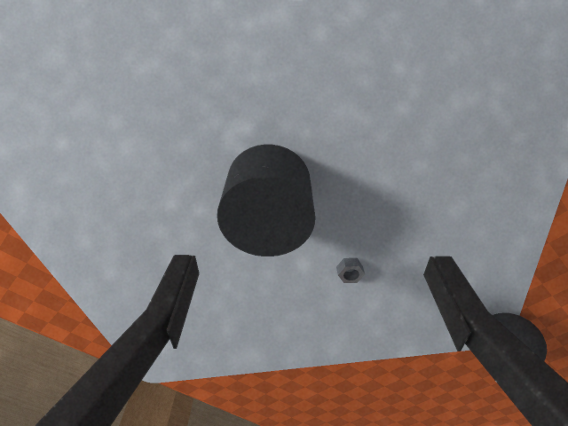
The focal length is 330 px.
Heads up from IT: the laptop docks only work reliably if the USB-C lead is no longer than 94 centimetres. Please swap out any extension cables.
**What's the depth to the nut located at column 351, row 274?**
Somewhere near 23 centimetres.

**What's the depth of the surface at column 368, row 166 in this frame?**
The camera is 18 centimetres from the surface at column 368, row 166.

